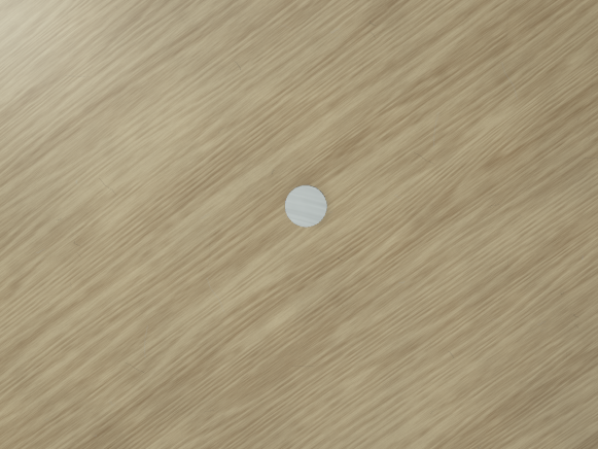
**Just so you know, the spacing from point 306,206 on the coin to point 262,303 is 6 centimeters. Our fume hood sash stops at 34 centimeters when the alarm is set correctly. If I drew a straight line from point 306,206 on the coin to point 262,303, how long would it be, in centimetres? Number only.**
6

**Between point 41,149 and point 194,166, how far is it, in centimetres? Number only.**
8

